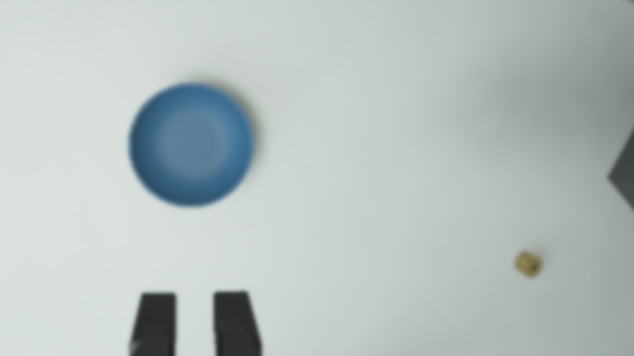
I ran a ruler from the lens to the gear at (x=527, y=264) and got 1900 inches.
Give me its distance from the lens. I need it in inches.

1900 inches can't be right. It looks like about 18.6 inches.

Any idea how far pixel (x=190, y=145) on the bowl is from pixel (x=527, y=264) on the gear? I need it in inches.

12.4 inches

